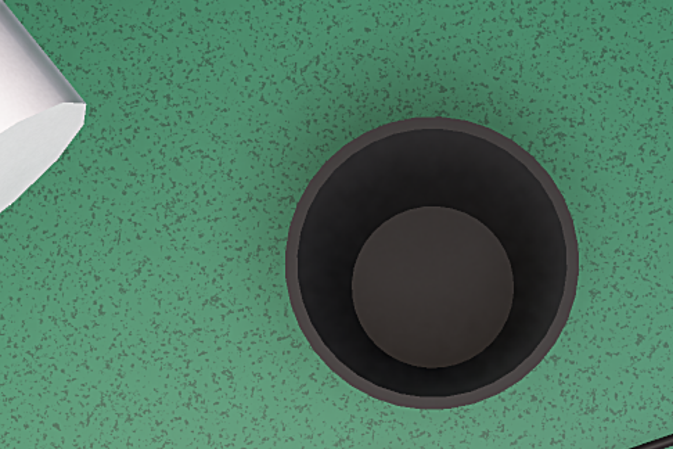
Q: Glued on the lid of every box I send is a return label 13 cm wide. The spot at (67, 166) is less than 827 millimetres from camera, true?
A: yes
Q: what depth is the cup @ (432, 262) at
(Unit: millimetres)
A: 662 millimetres
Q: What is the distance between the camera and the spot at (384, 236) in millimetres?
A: 663 millimetres
